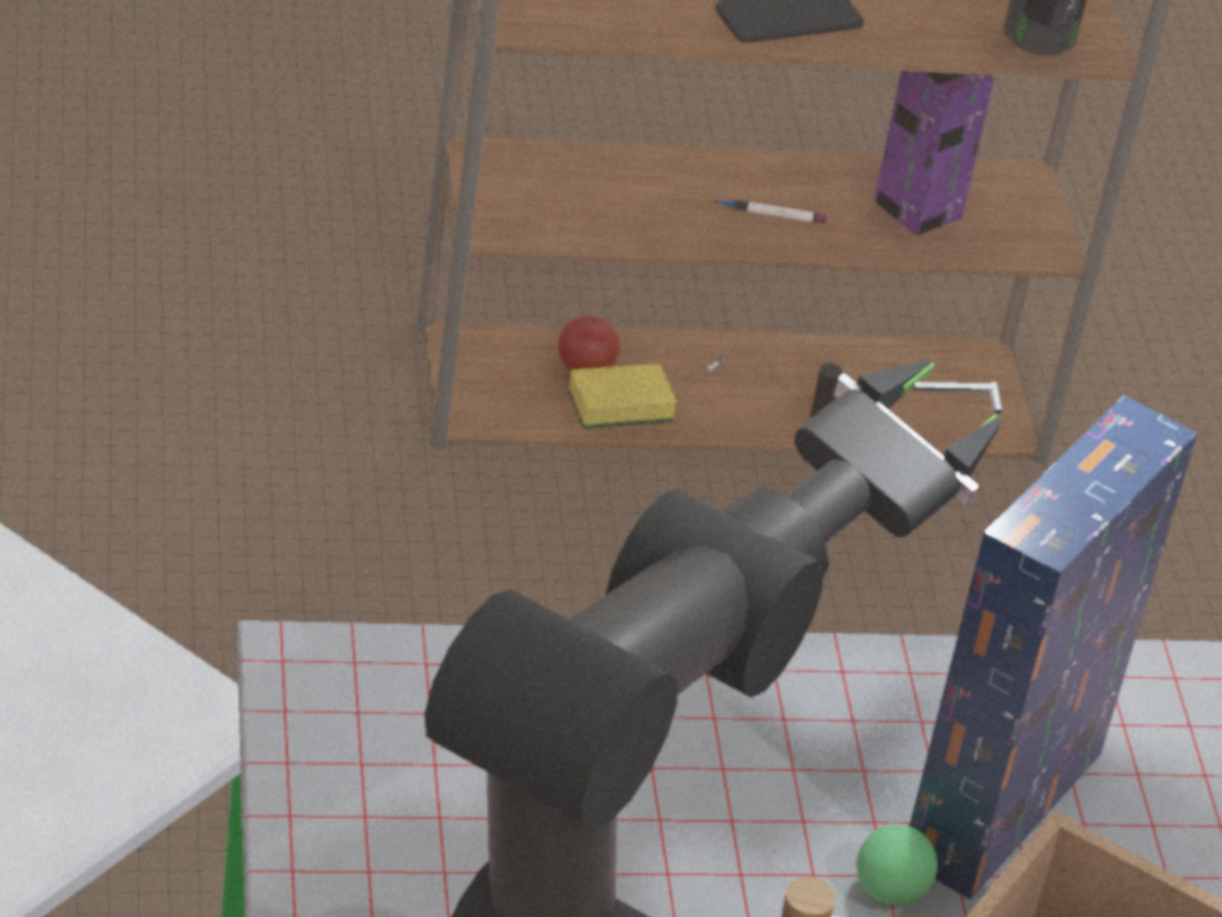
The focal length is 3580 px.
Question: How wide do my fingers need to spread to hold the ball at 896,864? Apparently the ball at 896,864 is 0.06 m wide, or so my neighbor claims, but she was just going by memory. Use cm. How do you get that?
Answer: Distance ≈ 240.8 cm
Opposite edges: (857, 865), (936, 865)
Span in the image = 936 - 857 = 79 px
Actual span = distance * span in the image / focal length = 240.8 * 79 / 3580 = 5.3 cm
